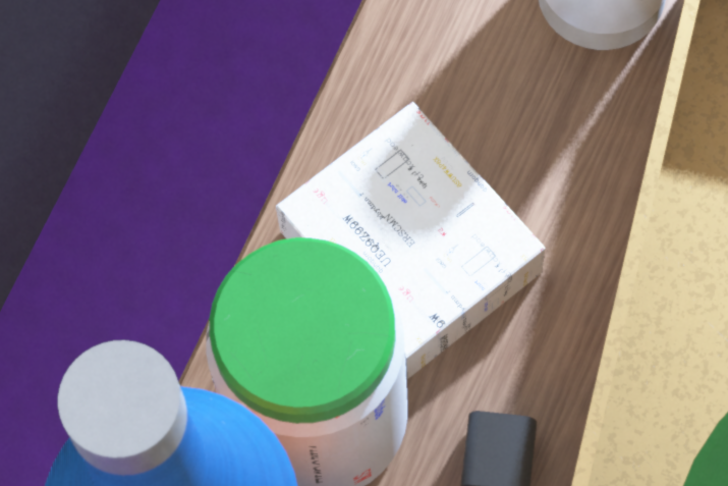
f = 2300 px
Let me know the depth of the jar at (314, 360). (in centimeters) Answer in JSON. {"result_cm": 76.9}
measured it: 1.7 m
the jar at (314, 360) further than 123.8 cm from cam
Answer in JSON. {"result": true}
